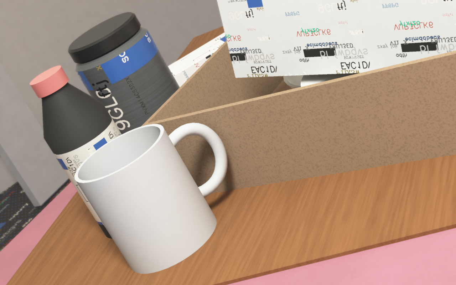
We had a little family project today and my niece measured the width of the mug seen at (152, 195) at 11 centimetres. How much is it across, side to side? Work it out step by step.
Real span ≈ 11.0 cm (from the question)
No estimate is needed, so the answer is 11.0 cm.
